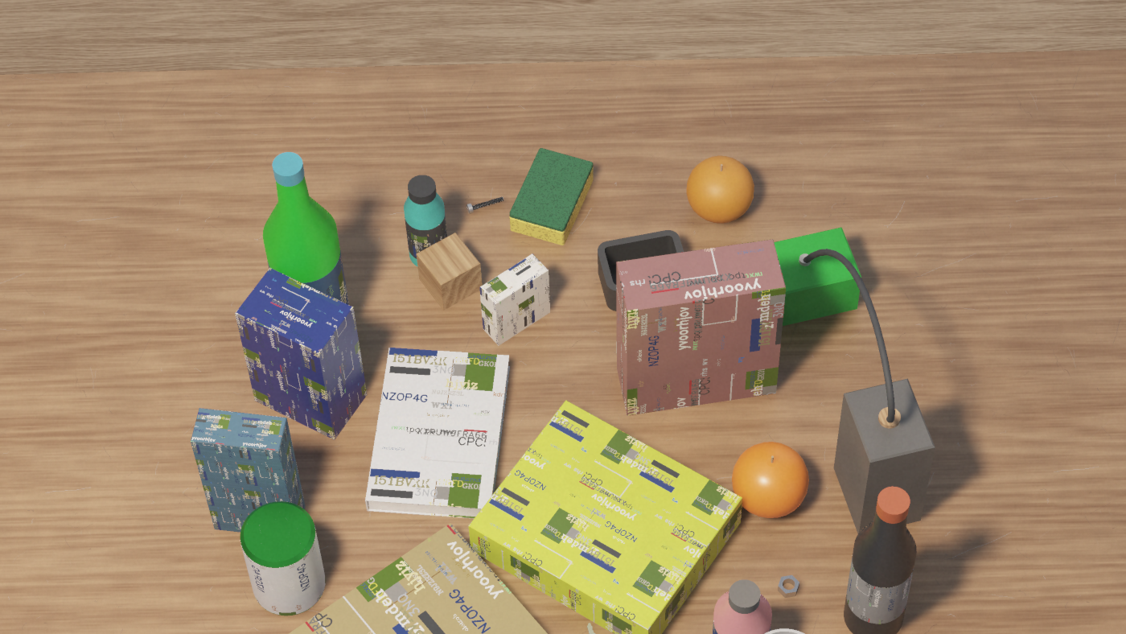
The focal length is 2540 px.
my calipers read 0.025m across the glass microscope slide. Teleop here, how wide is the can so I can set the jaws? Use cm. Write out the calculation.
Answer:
Distance: about 248.8 cm
Edges: (246, 567), (319, 549)
Size in the image = sqrt((319 - 246)^2 + (567 - 549)^2) = 75 px
Real size = distance * size in the image / focal length = 248.8 * 75 / 2540 = 7.3 cm
